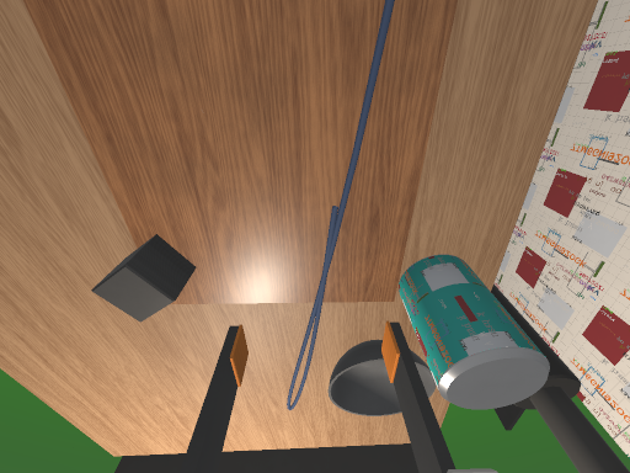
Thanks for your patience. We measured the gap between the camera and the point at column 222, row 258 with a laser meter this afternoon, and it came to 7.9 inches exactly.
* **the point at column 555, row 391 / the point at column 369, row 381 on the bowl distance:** 7.7 inches
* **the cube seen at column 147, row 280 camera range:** 6.4 inches
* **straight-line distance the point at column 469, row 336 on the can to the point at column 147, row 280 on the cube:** 7.7 inches
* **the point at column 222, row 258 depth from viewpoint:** 7.9 inches
